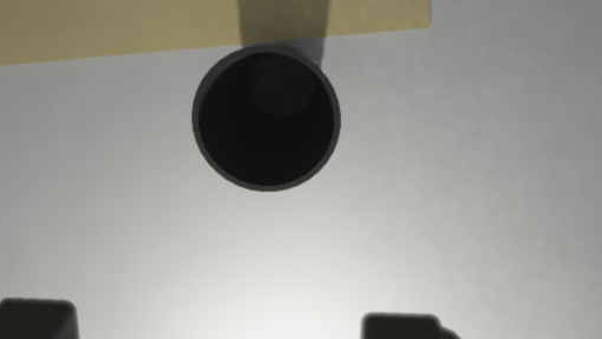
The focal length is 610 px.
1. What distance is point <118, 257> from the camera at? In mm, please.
425 mm.
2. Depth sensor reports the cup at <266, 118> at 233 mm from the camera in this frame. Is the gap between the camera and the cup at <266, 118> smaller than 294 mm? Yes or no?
Yes.
